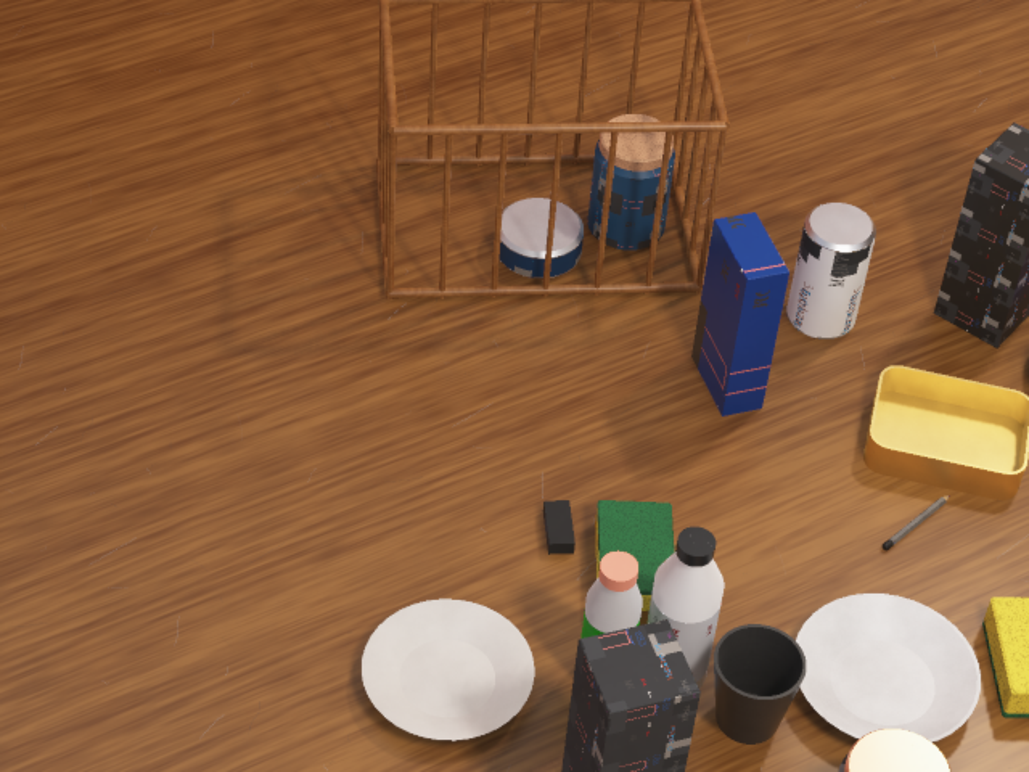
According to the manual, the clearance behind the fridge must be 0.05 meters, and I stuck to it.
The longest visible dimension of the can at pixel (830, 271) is 0.13 meters.
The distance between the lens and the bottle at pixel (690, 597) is 1.74 meters.
